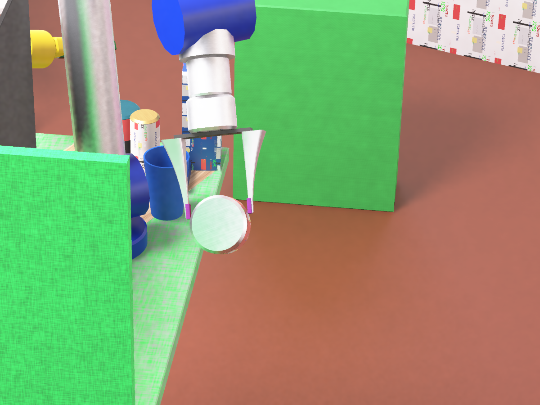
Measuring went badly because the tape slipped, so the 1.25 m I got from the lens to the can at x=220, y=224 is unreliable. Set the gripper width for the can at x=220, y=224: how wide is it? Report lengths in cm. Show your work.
Distance from the camera: about 249.1 cm
Edge pixels: (190, 217), (249, 232)
Size in pixels = sqrt((249 - 190)^2 + (232 - 217)^2) = 61 px
Focal length: about 1730 px
Real size = distance from the camera * size in pixels / focal length = 249.1 * 61 / 1730 = 8.8 cm
